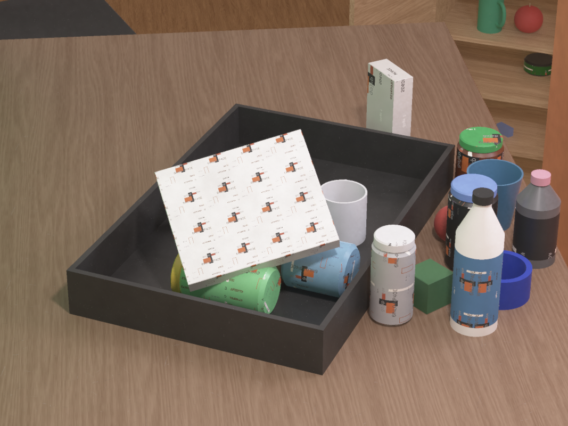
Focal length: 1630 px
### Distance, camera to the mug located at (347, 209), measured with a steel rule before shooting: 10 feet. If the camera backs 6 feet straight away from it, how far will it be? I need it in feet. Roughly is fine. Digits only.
16

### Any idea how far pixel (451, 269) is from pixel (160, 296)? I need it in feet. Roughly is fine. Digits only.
2

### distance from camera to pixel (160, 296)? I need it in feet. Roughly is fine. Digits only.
9

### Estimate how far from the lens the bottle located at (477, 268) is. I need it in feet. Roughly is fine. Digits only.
9

